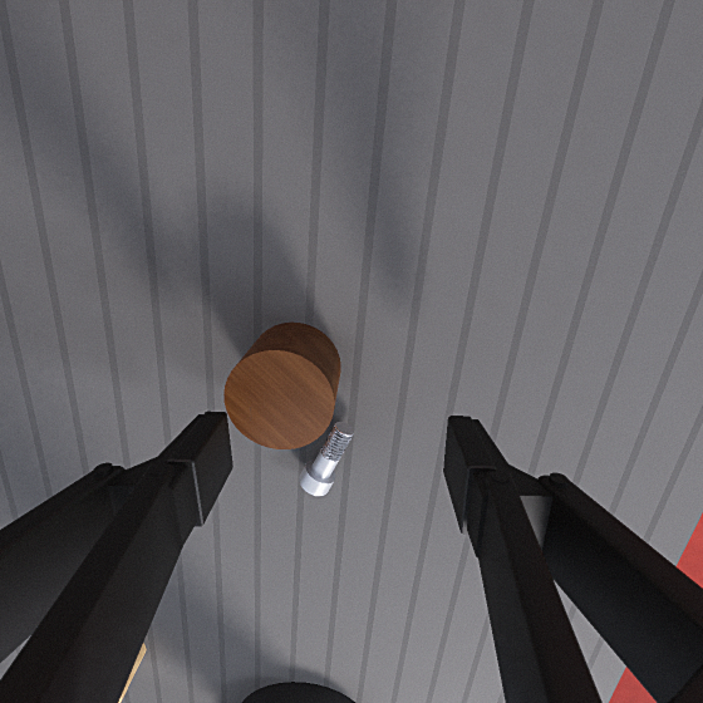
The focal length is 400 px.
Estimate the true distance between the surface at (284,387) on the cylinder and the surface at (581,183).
13.2 cm
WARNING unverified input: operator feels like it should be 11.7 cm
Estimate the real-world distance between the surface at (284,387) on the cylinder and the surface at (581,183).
13.2 cm
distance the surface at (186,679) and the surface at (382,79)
35.1 cm
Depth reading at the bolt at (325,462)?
18.2 cm
